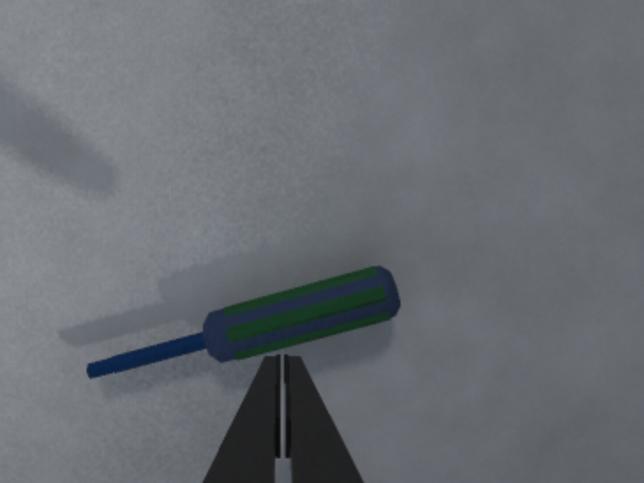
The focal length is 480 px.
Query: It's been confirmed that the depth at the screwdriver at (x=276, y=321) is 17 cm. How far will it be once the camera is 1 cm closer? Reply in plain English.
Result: That would be 16 cm.
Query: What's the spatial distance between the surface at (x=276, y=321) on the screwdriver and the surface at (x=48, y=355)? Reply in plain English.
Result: 9.7 cm
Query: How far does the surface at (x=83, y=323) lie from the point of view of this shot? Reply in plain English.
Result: The depth is 18.5 cm.
